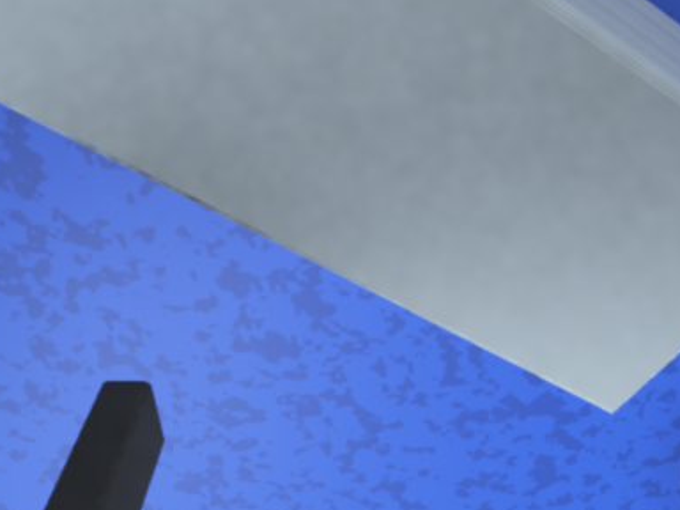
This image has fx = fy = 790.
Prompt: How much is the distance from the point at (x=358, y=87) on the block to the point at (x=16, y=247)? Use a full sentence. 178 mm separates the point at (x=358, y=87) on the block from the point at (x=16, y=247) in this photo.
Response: Taking depth into account, the point at (x=358, y=87) on the block and the point at (x=16, y=247) are 178 mm apart.

